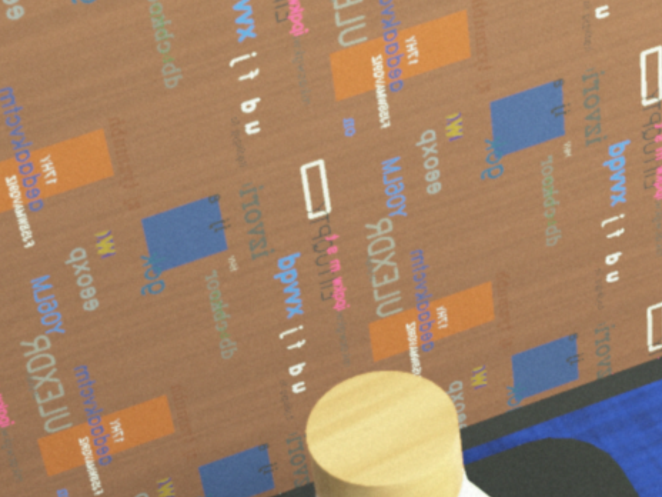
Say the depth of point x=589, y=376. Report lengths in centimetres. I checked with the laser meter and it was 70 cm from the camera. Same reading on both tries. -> That's 70 cm.
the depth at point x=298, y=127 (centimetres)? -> The camera is 59.6 cm from point x=298, y=127.
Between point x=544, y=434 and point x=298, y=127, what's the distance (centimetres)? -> It comes to 30 cm.
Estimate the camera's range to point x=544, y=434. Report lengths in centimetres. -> 86.5 cm from the camera.
